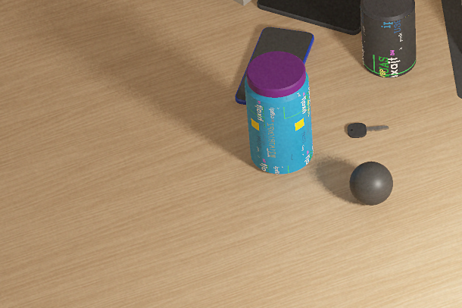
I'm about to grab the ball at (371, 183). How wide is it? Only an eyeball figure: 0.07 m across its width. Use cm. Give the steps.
Depth ≈ 321.7 cm
Endpoints: (349, 183), (392, 183)
Apparent span = 392 - 349 = 43 px
Focal length ≈ 2500 px
Physical span = depth * apparent span / focal length = 321.7 * 43 / 2500 = 5.5 cm
